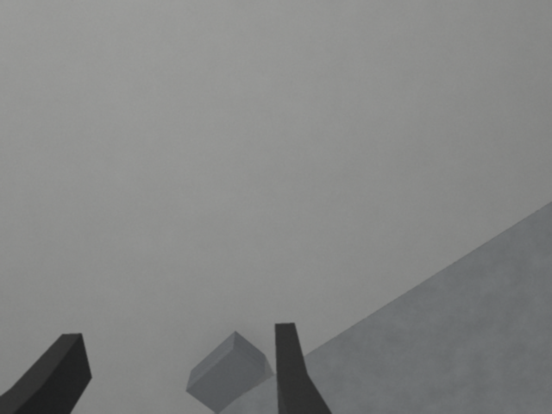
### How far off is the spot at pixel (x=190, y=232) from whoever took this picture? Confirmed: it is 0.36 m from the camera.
0.36 m.

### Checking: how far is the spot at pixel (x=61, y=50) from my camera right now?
Approx. 0.31 m.

